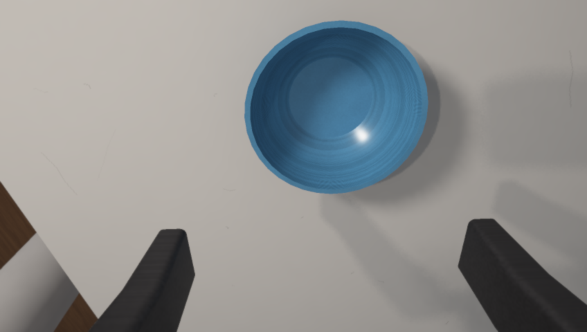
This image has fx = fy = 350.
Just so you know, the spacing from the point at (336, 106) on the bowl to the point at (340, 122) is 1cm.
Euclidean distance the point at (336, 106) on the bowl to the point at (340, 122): 1cm
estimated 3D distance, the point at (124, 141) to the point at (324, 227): 14cm
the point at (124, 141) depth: 21cm
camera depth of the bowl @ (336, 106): 20cm
